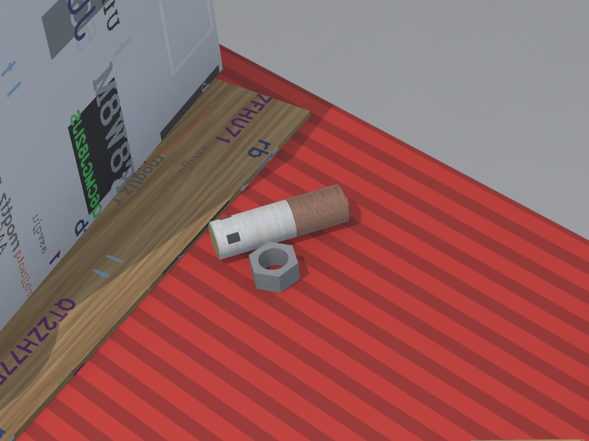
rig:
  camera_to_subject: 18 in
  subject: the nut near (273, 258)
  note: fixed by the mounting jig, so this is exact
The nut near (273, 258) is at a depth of 18 in.
